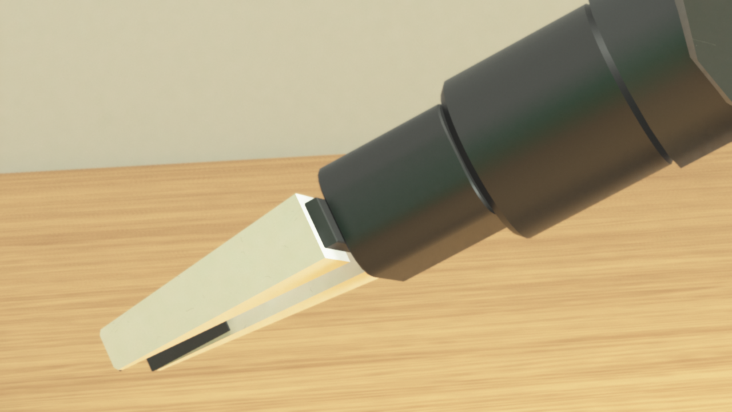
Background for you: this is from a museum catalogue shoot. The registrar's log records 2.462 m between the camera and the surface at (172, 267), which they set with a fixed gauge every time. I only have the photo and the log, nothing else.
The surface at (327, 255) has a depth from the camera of 0.734 m.
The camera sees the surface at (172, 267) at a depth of 2.462 m.
